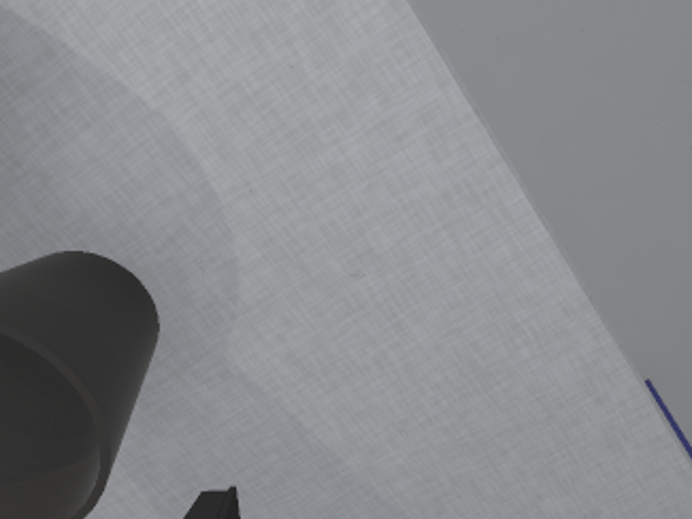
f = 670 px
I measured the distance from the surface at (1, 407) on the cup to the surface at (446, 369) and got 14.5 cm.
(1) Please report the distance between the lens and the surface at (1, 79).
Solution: 21.4 cm.
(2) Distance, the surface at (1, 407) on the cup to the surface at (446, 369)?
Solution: 14.5 cm.
